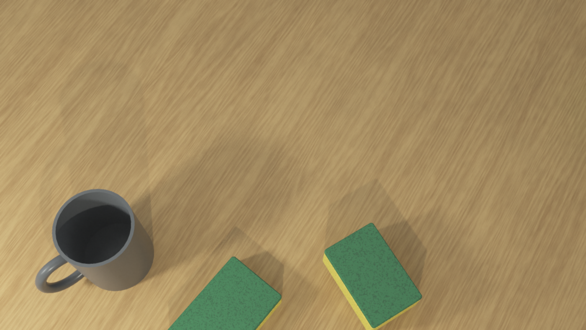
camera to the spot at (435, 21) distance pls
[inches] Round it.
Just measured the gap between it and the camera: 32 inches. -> 32 inches.
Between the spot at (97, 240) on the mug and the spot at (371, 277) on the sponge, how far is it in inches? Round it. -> 11 inches.
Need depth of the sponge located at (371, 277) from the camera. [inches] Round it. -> 26 inches.
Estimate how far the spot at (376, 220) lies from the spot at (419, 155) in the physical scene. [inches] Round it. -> 4 inches.
